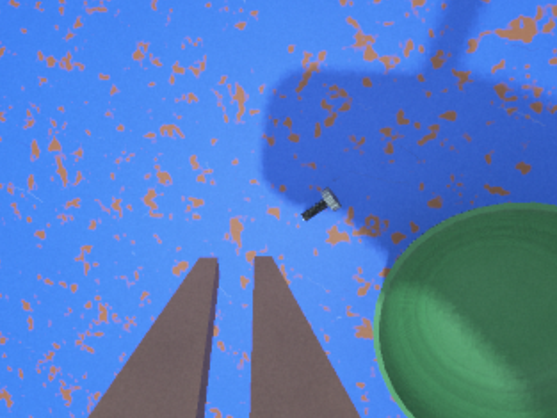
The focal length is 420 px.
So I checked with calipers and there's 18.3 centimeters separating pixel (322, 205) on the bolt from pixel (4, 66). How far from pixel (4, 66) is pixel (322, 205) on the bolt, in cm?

I get 18.3 centimeters.

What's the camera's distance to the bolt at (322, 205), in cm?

The camera is 19.2 centimeters from the bolt at (322, 205).

